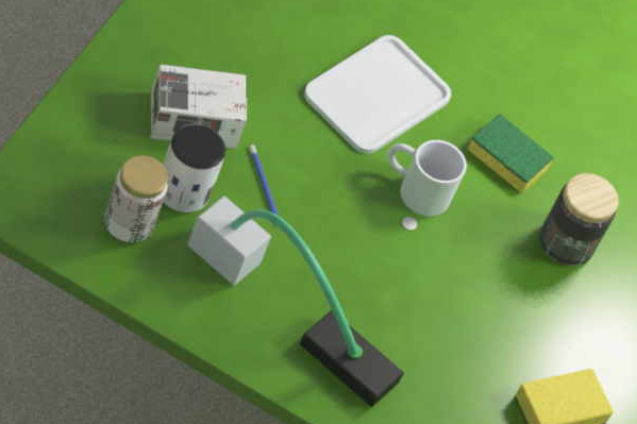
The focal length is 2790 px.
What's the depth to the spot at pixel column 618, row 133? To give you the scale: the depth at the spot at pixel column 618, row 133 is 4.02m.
4.02m
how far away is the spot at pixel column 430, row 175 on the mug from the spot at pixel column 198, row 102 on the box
0.35m
